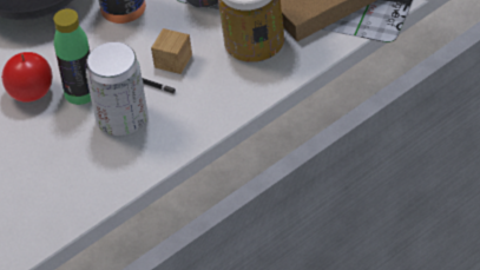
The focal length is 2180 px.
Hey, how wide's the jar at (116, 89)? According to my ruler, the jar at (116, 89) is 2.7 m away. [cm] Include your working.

Depth ≈ 270.0 cm (from the question)
Endpoints: (90, 94), (142, 83)
Apparent size = √((142 - 90)² + (94 - 83)²) = 53 px
Actual size = depth × apparent size / focal length = 270.0 × 53 / 2180 = 6.6 cm
